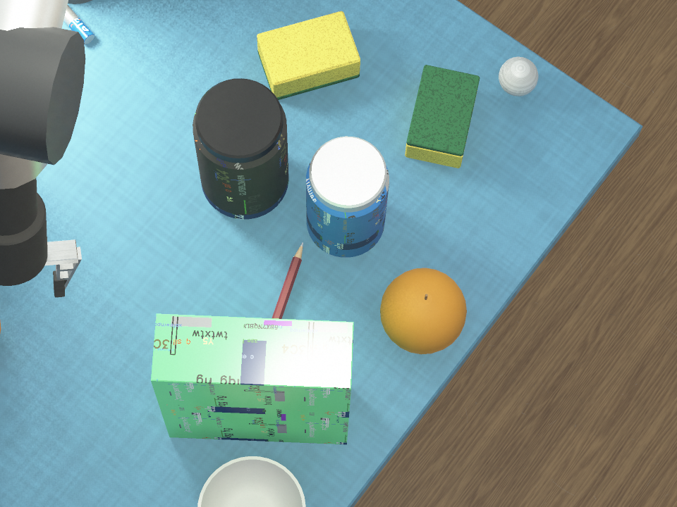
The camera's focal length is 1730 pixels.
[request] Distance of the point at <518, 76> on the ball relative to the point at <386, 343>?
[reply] It comes to 1 foot.
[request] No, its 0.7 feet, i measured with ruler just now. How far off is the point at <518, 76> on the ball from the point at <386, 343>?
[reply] Straight line: 0.7 feet.
